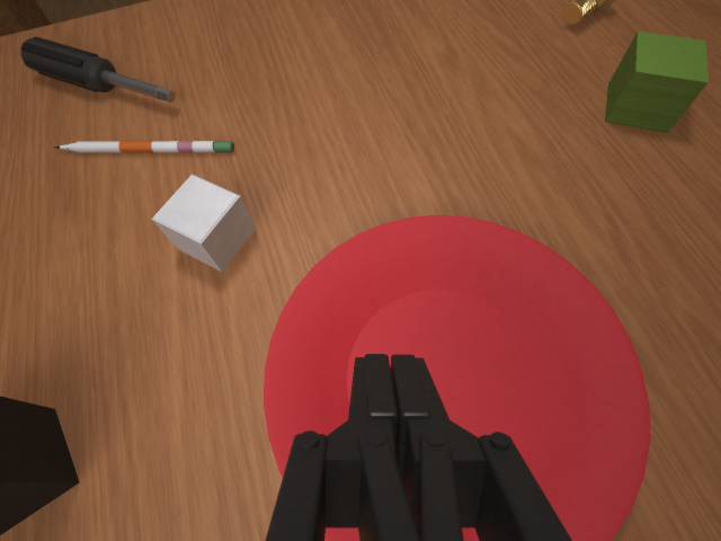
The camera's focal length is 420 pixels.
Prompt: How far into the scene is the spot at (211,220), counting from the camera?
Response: 22.5 cm

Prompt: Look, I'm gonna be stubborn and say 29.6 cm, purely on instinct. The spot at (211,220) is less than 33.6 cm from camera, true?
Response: yes

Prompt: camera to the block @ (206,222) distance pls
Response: 22.4 cm

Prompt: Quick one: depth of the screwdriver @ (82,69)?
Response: 30.8 cm

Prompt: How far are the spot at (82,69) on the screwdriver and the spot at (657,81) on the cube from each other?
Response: 39 cm

